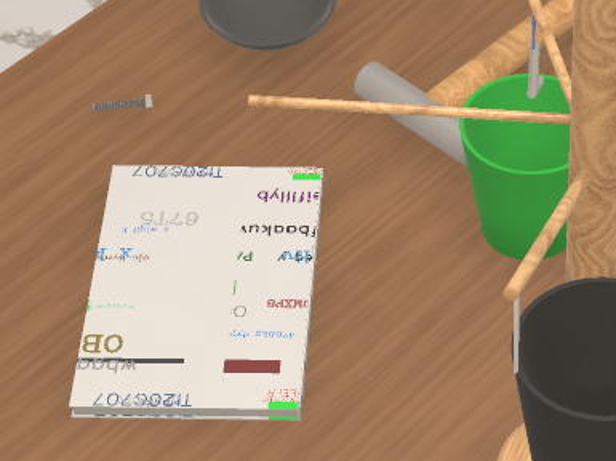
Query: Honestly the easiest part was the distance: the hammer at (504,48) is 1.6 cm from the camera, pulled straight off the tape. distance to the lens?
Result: 1.6 cm can't be right. It looks like about 1.62 m.
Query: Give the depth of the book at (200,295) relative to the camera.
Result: 1.48 m
